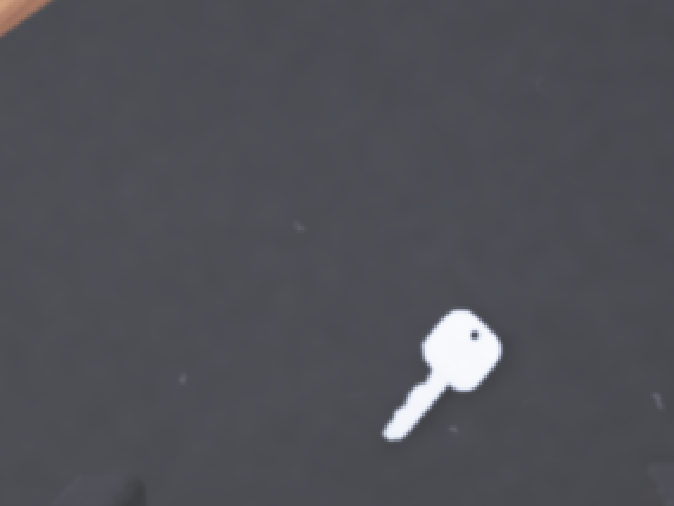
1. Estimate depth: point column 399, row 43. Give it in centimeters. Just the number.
27.9
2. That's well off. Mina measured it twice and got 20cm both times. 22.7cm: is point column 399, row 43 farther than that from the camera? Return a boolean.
false
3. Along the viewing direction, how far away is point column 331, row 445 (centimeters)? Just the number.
17.5
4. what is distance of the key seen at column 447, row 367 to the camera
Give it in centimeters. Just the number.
18
